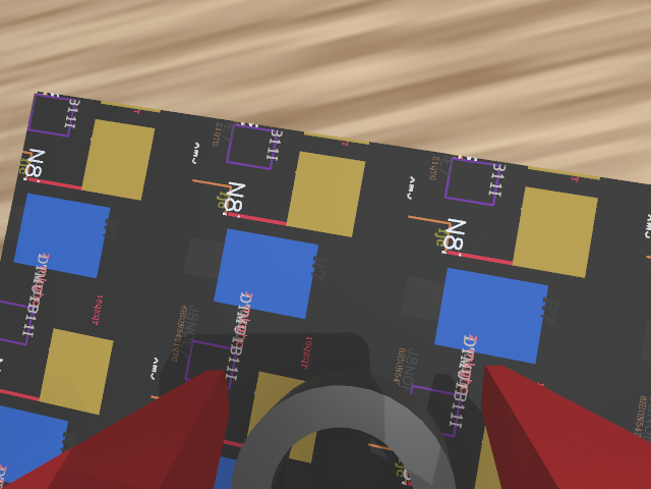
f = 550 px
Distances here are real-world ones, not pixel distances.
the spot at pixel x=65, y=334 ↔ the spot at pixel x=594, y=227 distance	141 millimeters
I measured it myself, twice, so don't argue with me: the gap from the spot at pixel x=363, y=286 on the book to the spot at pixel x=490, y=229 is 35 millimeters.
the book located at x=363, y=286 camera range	141 millimeters
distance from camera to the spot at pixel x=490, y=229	138 millimeters
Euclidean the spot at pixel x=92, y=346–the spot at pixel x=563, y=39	151 millimeters
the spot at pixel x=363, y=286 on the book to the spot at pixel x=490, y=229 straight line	35 millimeters
